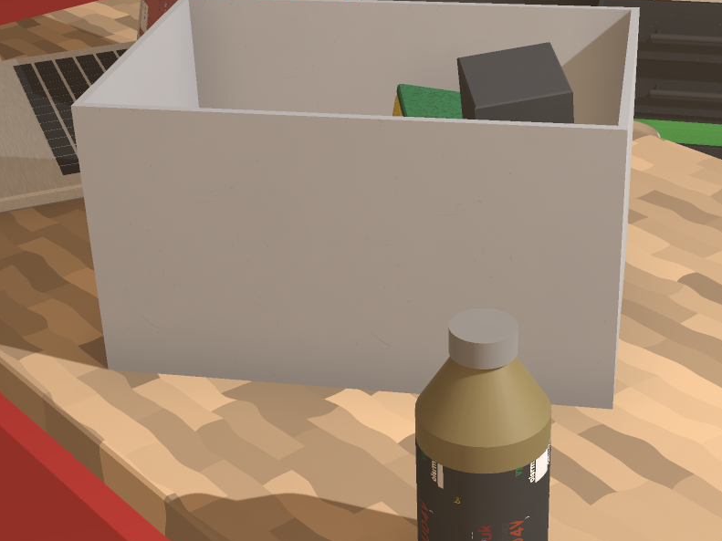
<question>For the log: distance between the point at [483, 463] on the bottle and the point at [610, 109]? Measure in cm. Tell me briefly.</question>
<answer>That's roughly 37.9 cm.</answer>
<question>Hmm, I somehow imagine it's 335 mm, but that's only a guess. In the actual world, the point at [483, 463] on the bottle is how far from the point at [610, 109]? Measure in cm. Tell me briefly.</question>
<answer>Approximately 37.9 cm.</answer>
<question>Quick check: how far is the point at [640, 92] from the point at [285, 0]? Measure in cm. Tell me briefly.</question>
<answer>The distance is about 170 cm.</answer>
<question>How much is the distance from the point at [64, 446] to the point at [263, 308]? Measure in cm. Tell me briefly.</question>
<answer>Around 14.4 cm, point to point.</answer>
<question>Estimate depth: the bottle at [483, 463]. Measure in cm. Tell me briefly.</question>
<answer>Depth: 61.3 cm.</answer>
